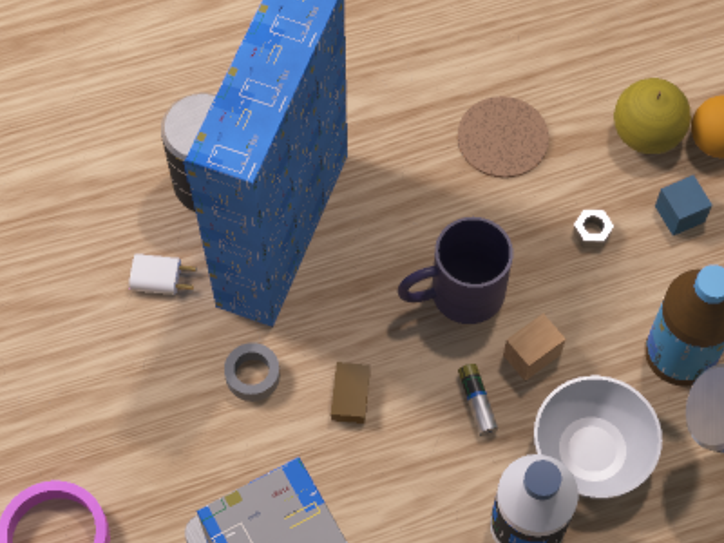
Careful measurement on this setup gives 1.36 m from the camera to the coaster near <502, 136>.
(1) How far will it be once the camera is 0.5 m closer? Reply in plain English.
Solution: Going by the figure you gave, it's 0.86 m.
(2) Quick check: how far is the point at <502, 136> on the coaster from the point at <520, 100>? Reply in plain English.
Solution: It comes to 0.04 m.
